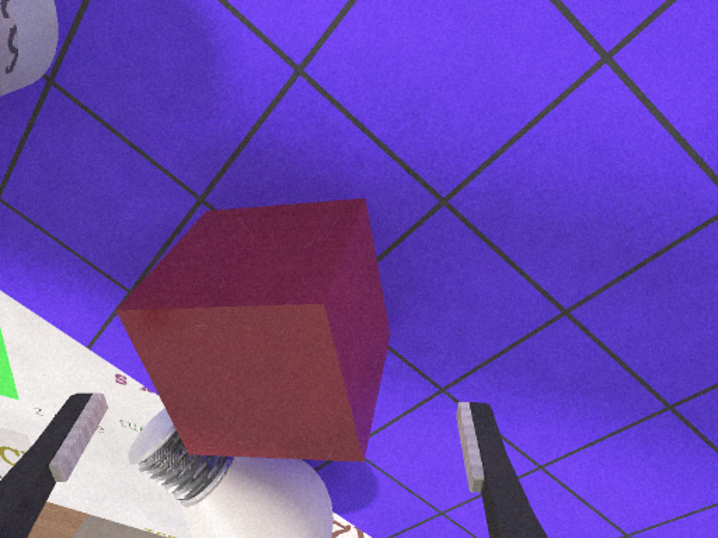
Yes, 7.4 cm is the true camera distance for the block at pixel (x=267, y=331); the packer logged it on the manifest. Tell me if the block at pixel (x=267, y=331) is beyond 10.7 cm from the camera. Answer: No
